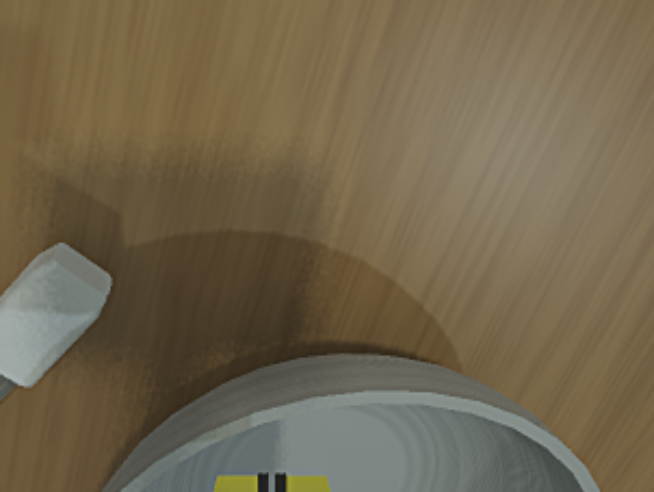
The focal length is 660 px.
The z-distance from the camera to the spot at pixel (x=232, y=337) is 16.5 cm.
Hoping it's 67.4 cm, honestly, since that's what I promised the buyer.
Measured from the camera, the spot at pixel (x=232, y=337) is 16.5 cm away.
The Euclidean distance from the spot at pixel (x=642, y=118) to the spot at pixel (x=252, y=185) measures 9.1 cm.
